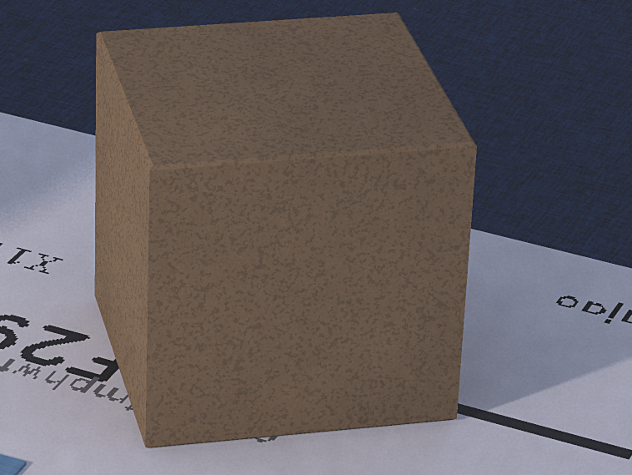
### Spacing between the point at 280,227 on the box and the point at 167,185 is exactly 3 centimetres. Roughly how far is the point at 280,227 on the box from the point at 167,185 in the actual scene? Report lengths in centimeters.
3 centimetres

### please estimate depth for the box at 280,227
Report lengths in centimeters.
72.4 centimetres

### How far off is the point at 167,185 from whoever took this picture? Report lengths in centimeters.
71.2 centimetres

